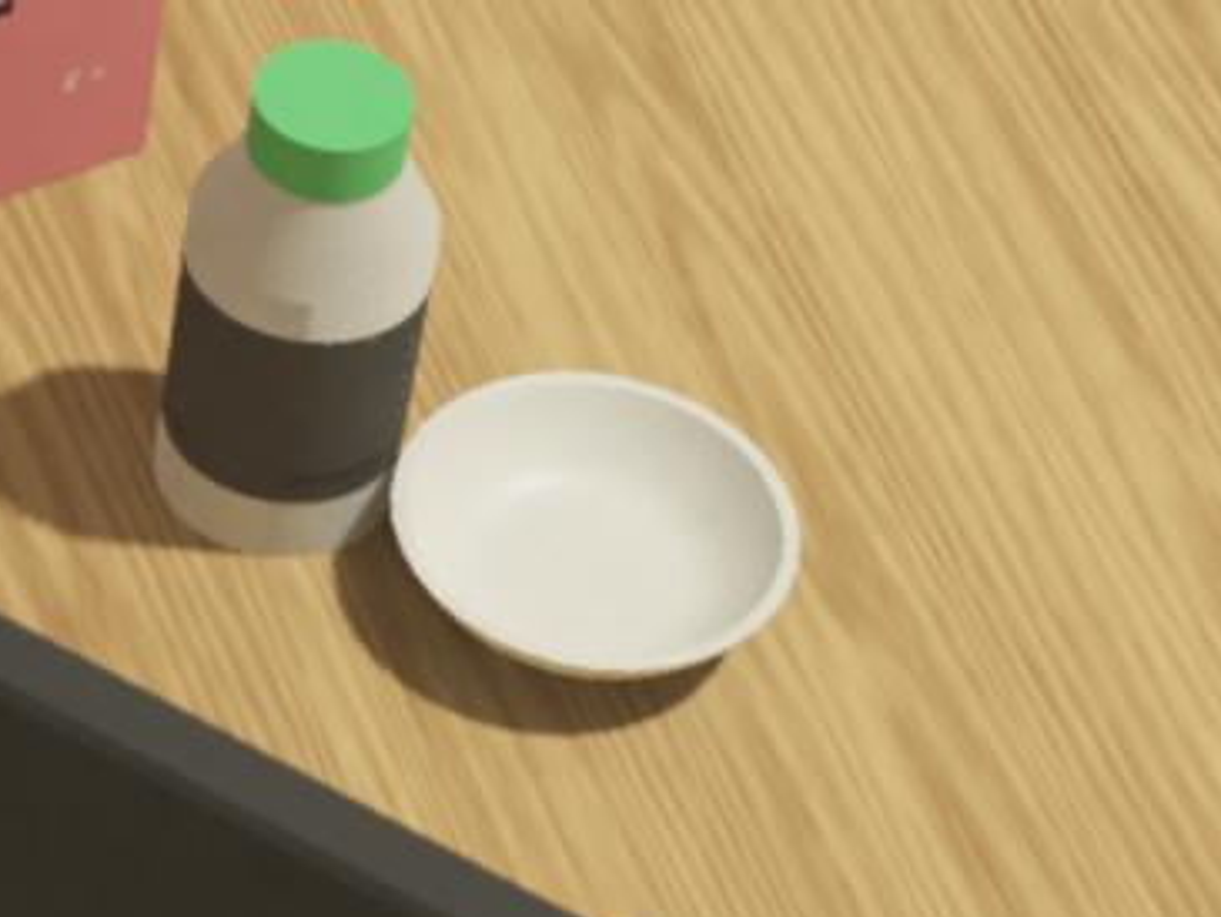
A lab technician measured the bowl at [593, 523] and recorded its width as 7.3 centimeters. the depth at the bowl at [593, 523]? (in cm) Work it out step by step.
Actual span ≈ 7.3 cm, as given
Endpoints: (392, 492), (795, 559)
Span in pixels = √((795 − 392)² + (559 − 492)²) = 409 px
Focal length ≈ 5530 px
Depth = focal length × actual span / span in pixels = 5530 × 7.3 / 409 = 98.7 cm
